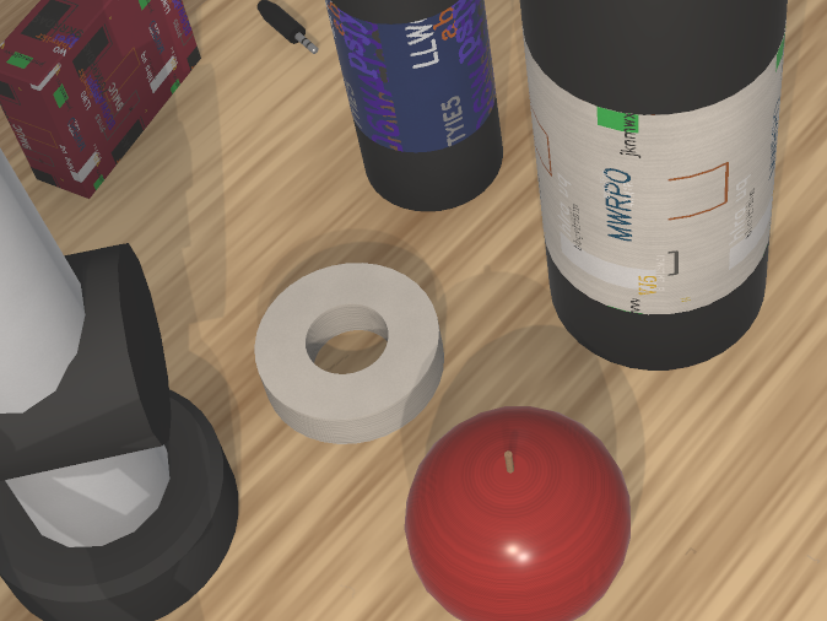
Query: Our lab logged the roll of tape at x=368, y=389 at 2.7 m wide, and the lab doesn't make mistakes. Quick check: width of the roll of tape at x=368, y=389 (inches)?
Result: Roughly 2.7 inches. The 2.7 m figure must have the wrong number or unit.
